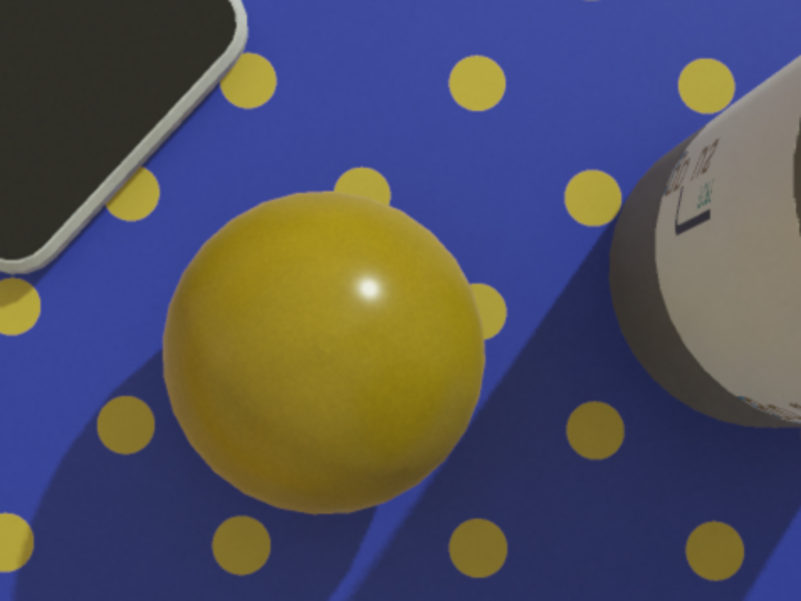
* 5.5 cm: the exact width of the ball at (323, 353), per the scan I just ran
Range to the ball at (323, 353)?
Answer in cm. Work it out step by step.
Actual size: about 5.5 cm (given)
Opposite edges: (163, 352), (484, 352)
Apparent size = 484 - 163 = 321 px
Focal length: about 1620 px
Distance = focal length * actual size / apparent size = 1620 * 5.5 / 321 = 27.8 cm
